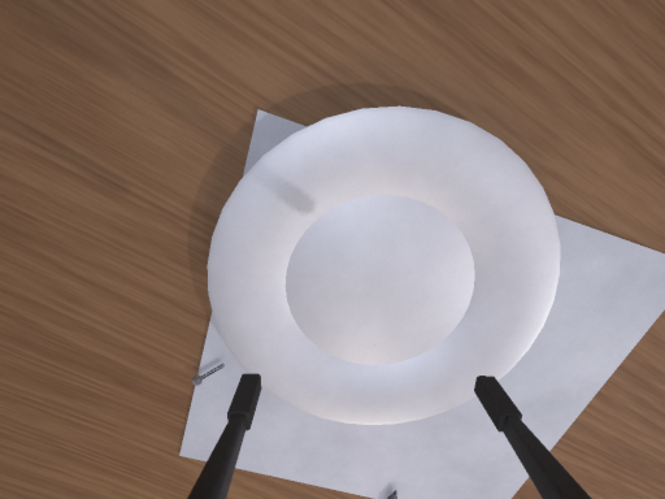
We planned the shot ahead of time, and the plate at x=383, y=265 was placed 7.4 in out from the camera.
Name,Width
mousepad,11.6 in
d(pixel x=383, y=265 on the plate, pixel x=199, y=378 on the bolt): 6 in.
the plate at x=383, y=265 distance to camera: 7.4 in.
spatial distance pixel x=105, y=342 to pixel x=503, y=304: 10.6 in.
